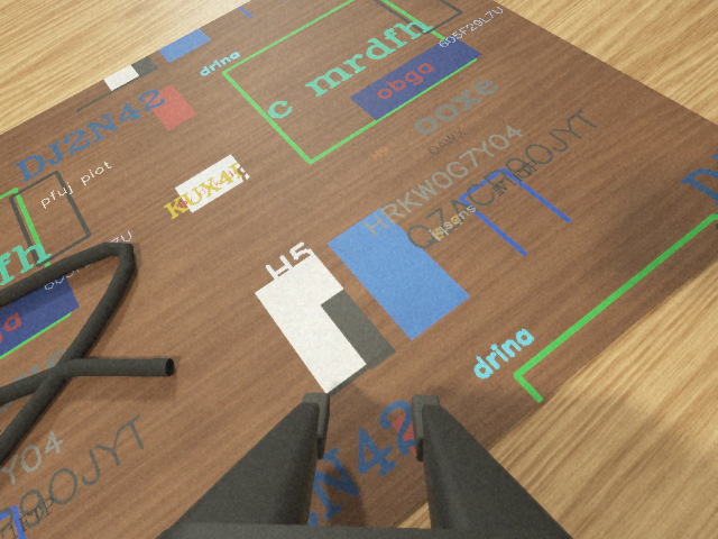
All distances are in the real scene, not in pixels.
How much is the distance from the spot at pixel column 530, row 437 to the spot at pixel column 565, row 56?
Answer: ~16.7 centimetres.
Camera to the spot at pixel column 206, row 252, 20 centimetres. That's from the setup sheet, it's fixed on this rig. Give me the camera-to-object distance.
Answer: 20 centimetres.
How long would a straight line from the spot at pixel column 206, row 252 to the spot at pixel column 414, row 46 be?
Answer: ~13.7 centimetres.
